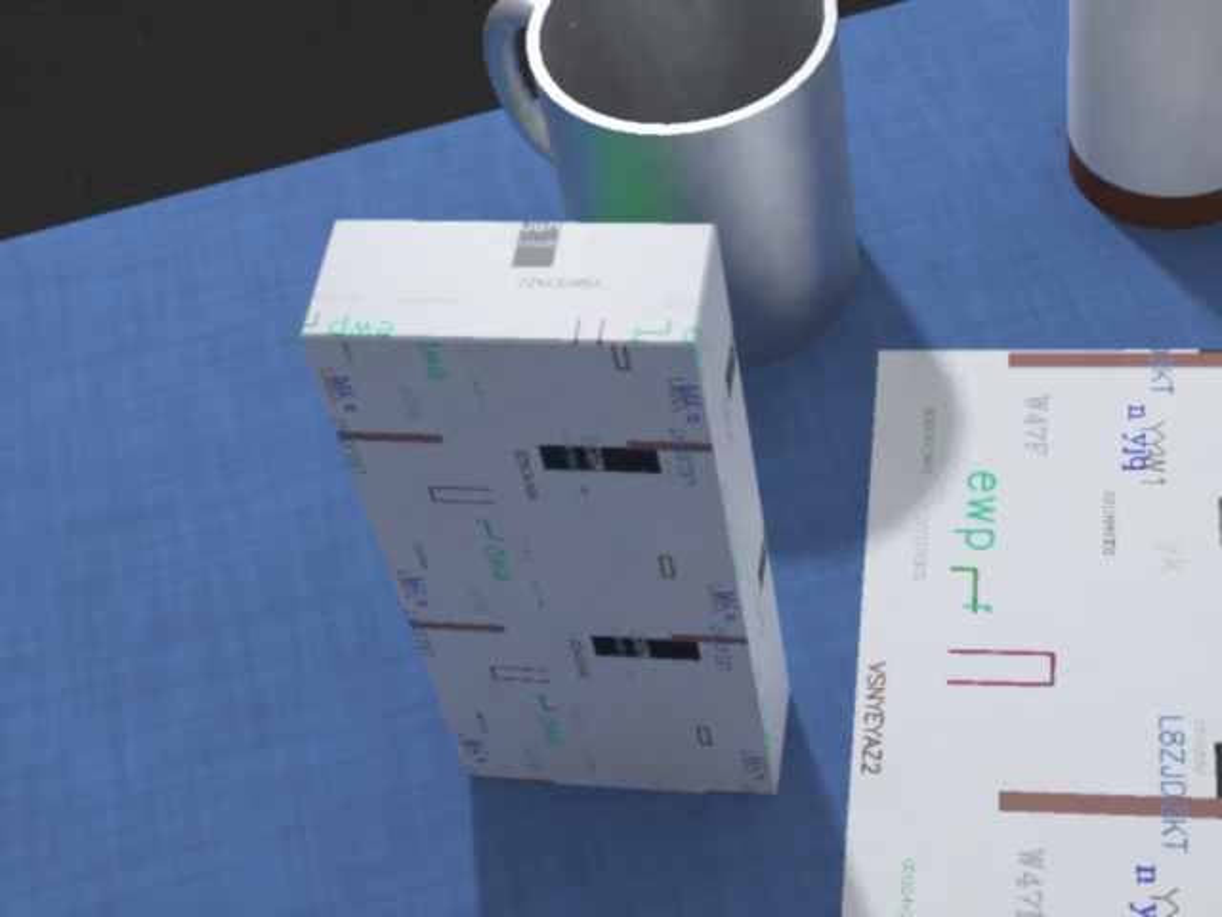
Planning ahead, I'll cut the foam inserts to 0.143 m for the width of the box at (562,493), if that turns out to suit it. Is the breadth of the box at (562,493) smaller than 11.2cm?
Yes

